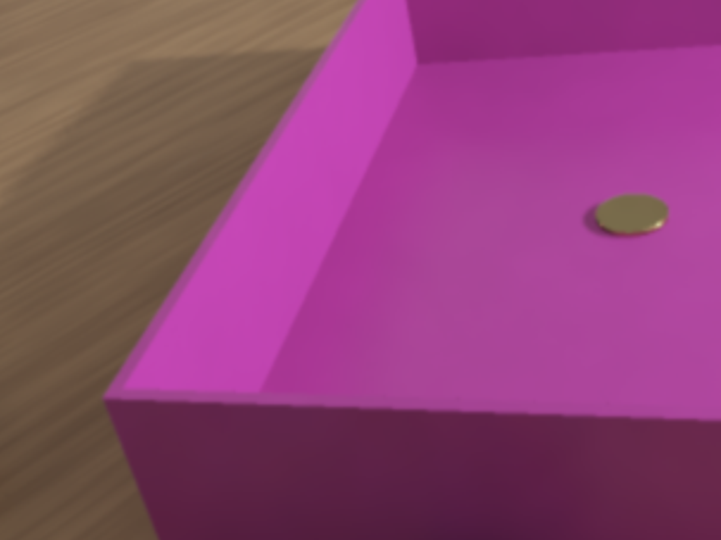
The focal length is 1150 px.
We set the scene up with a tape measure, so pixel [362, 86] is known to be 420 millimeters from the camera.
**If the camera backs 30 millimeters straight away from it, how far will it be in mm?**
450

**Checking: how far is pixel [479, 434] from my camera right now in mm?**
232

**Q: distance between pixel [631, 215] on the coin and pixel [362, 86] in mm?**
114

